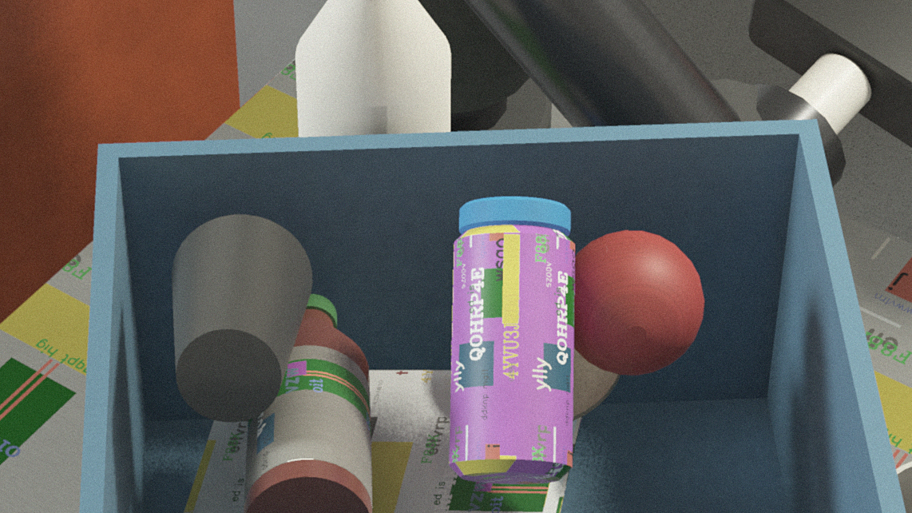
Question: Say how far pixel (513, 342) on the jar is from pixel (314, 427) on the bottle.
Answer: Close to 0.11 metres.

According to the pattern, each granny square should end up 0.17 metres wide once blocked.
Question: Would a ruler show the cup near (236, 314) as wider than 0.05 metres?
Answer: Yes

